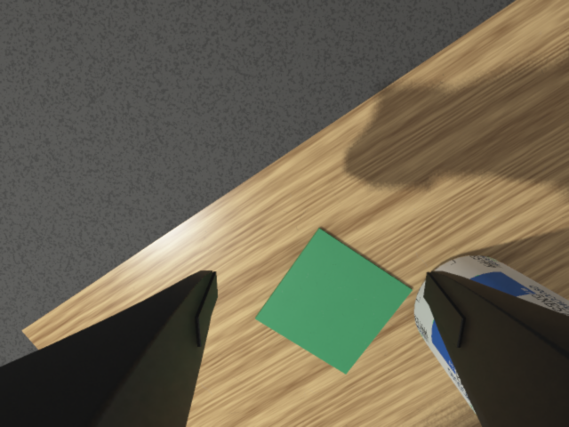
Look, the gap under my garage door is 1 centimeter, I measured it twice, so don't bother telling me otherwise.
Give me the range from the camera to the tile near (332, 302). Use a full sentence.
Relative to the camera, the tile near (332, 302) sits at a depth of 22.2 centimeters.
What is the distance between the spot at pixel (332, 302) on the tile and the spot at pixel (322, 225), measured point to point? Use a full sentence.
Between the spot at pixel (332, 302) on the tile and the spot at pixel (322, 225), the distance is 4.7 centimeters.
